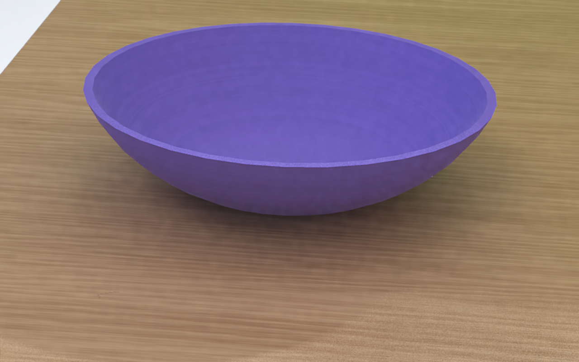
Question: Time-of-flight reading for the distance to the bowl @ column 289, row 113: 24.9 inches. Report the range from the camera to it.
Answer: 24.9 inches

